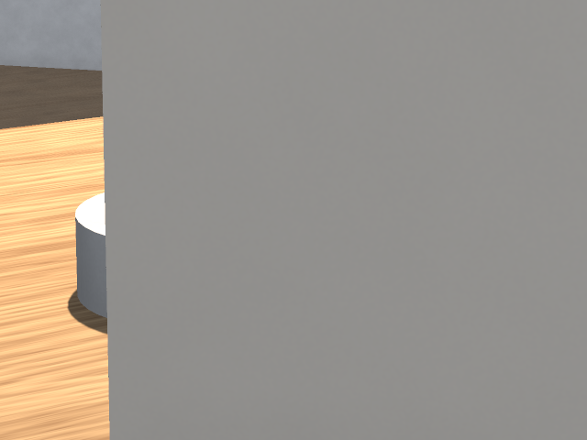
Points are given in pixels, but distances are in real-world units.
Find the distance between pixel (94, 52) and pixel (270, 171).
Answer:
3832 millimetres
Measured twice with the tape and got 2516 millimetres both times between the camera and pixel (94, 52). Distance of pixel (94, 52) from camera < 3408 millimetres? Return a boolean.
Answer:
true
